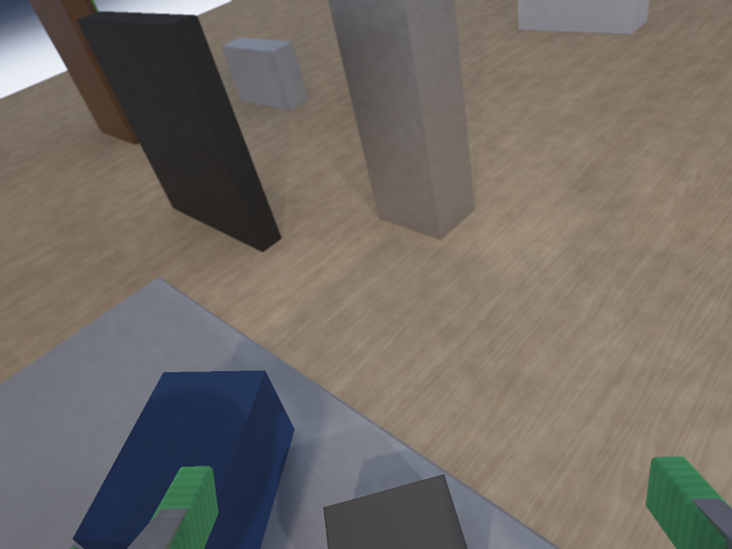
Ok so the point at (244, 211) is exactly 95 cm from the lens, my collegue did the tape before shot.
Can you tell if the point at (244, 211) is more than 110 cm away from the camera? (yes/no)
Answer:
no
